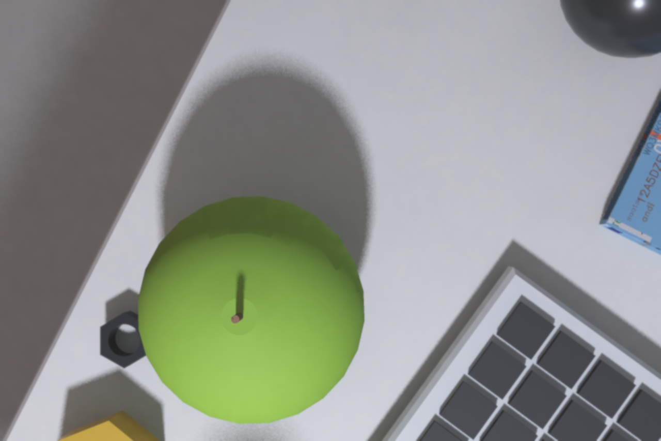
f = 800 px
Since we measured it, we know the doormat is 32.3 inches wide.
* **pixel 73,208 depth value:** 43.2 inches
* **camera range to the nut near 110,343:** 12.6 inches
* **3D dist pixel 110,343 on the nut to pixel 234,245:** 3.7 inches
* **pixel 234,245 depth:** 10.2 inches
